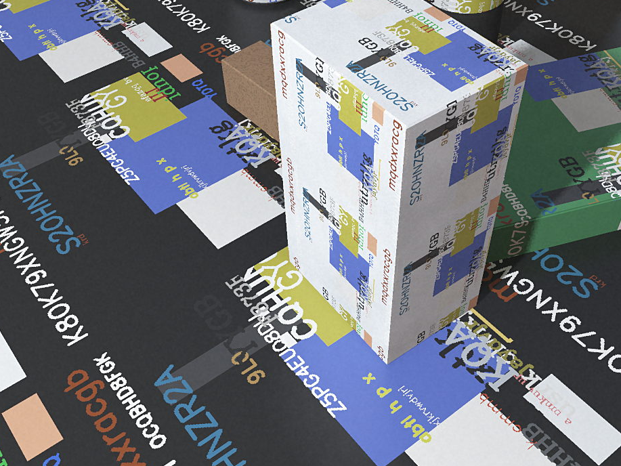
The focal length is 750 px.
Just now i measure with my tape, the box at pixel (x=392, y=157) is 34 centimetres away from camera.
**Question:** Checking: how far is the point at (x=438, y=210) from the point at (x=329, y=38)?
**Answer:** 10 centimetres

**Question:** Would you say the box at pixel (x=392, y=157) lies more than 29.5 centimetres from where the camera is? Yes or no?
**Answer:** Yes

